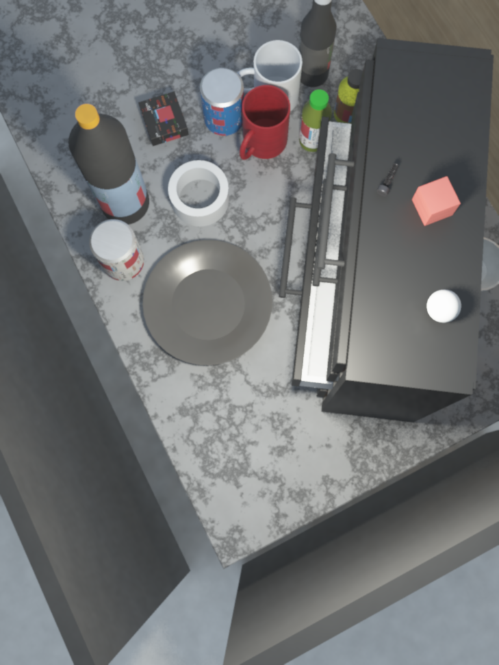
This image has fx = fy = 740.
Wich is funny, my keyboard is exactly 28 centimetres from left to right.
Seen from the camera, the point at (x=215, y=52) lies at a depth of 138.3 centimetres.
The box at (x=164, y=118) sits 132.3 centimetres from the camera.
